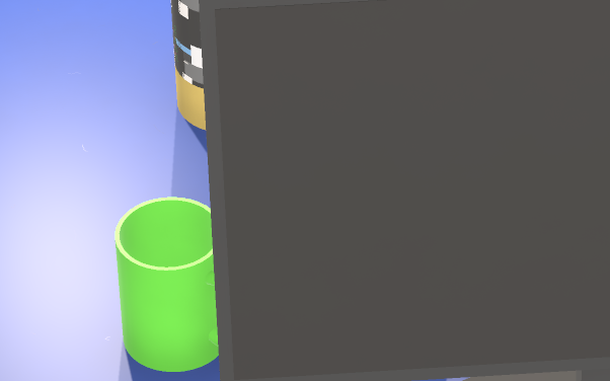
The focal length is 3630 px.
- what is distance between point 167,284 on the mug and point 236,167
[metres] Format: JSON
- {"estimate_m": 0.24}
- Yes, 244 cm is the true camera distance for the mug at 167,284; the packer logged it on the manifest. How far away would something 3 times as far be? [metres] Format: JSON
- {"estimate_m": 7.32}
